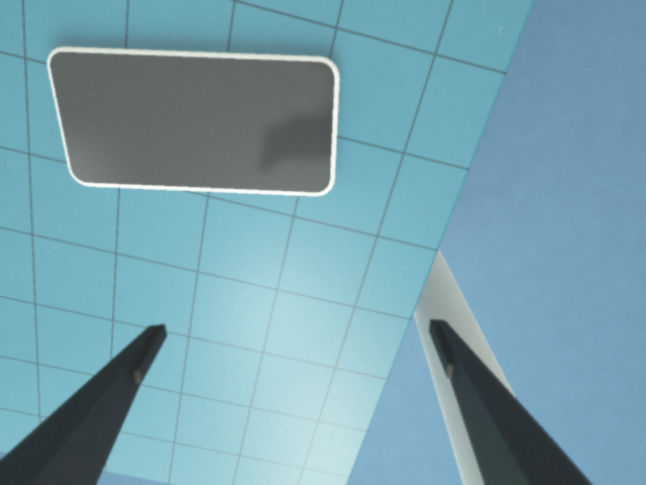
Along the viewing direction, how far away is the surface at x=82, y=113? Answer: 23.5 centimetres
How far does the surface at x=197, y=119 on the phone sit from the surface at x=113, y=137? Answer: 4.9 centimetres
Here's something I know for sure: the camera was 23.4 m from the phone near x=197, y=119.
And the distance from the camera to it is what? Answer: It looks closer to 23.4 centimetres, so I'd double-check that 23.4 m.
